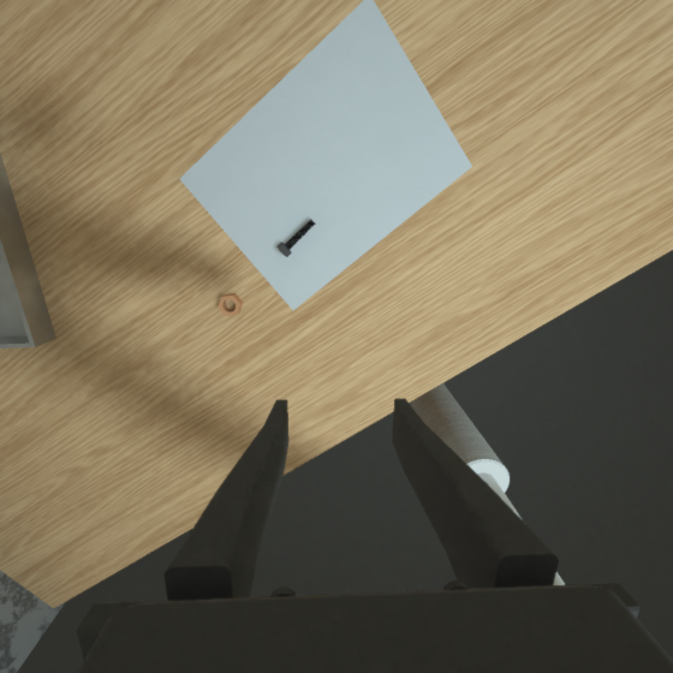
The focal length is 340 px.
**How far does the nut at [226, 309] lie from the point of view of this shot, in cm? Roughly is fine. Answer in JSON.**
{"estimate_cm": 44}

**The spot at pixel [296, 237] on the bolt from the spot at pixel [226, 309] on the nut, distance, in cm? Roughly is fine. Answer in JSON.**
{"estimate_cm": 13}

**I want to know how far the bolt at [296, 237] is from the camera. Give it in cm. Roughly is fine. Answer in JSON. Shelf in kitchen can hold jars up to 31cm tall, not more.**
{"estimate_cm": 41}

